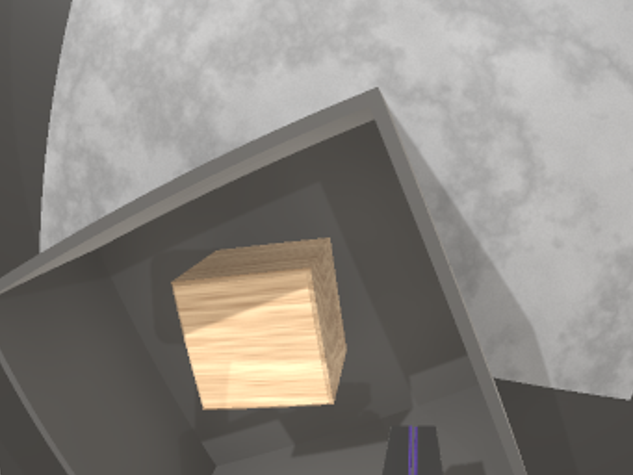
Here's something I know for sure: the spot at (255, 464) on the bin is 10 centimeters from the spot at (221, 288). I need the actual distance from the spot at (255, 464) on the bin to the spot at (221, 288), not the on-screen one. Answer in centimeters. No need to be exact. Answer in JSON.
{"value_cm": 10}
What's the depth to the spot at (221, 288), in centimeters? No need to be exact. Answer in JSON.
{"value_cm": 15}
